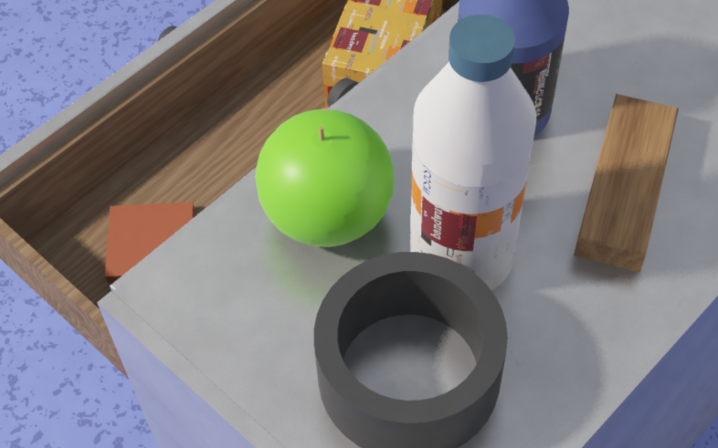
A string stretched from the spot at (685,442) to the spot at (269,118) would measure 472 mm.
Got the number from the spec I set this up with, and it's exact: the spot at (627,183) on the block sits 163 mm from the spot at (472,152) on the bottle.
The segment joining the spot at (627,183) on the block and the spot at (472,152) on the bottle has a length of 163 mm.
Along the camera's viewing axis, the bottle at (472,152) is 569 mm out.
